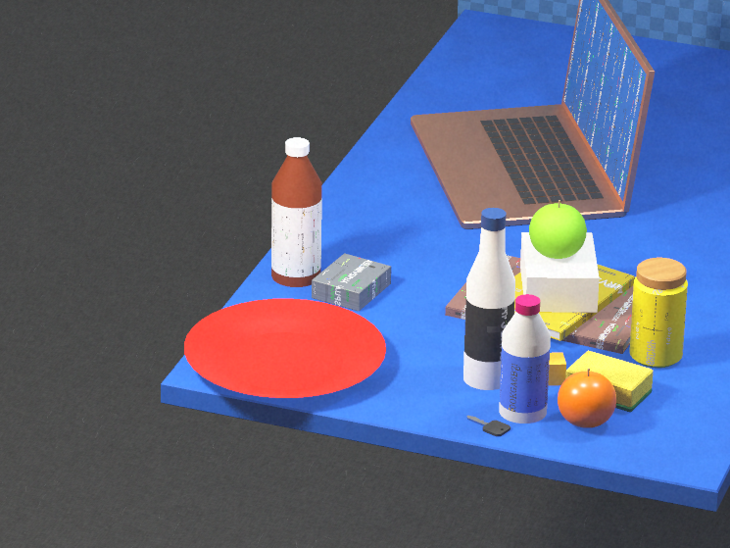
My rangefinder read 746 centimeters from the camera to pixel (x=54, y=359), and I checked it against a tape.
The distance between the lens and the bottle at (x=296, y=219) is 570 centimeters.
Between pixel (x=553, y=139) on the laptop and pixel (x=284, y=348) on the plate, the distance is 88 centimeters.
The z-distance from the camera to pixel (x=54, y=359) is 746 centimeters.
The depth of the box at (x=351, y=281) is 571 centimeters.
